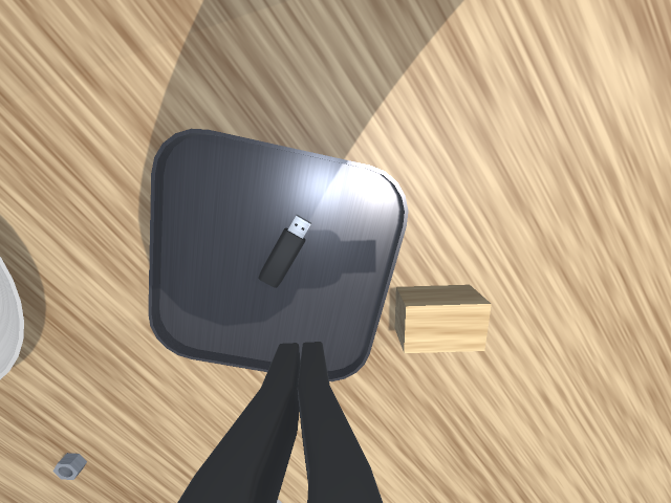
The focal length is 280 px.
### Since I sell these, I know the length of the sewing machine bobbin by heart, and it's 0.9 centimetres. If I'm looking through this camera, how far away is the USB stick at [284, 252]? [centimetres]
19.5

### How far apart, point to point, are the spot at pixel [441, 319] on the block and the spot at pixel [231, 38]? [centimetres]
21.7

